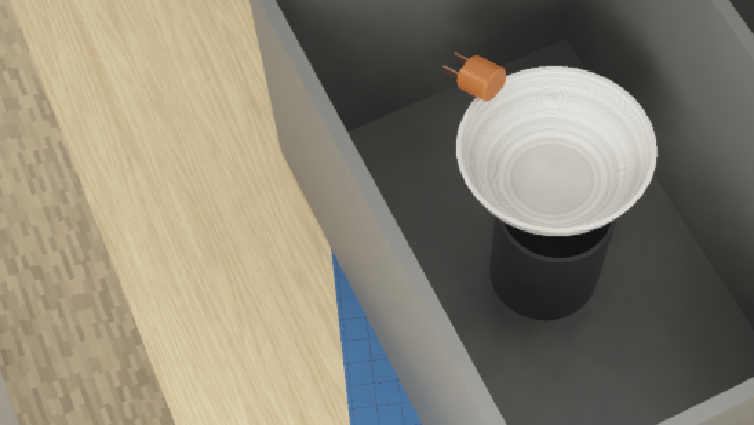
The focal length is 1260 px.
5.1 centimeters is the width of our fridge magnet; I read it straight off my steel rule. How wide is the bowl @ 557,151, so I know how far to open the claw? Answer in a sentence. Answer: The span of the bowl @ 557,151 from edge to edge is 12.4 centimeters.
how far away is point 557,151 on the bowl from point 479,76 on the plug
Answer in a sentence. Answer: Point 479,76 on the plug and point 557,151 on the bowl are 8.2 centimeters apart.
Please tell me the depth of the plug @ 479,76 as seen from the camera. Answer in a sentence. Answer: The plug @ 479,76 has a depth from the camera of 82.5 centimeters.
